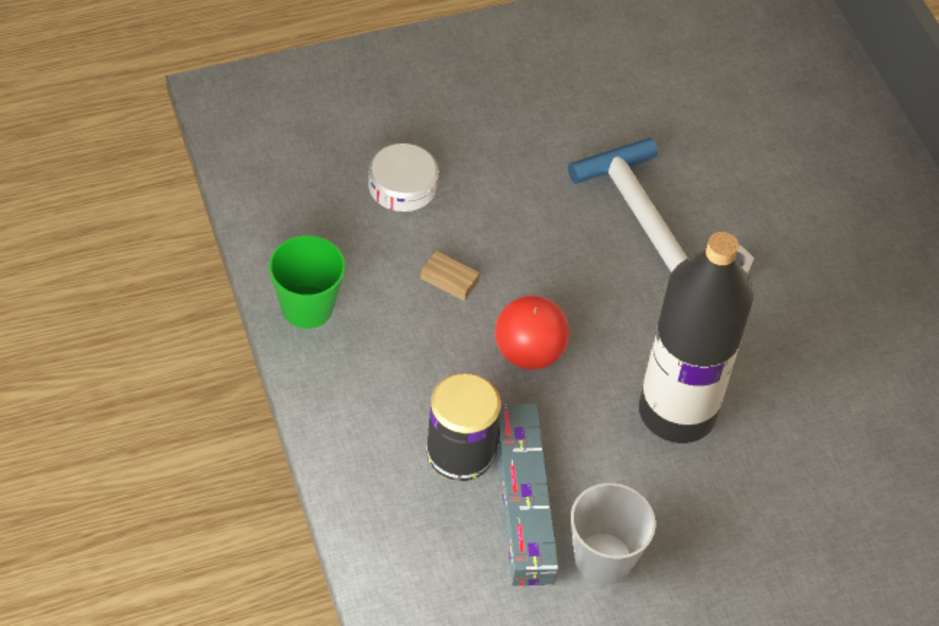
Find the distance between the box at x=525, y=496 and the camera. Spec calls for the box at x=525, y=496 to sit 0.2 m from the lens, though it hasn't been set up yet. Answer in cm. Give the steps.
Physical span ~ 5.0 cm
Endpoints: (502, 497), (548, 492)
Span in pixels = sqrt((548 - 502)**2 + (497 - 492)**2) = 46 px
Focal length ~ 1940 px
Depth = focal length * physical span / span in pixels = 1940 * 5.0 / 46 = 210.9 cm
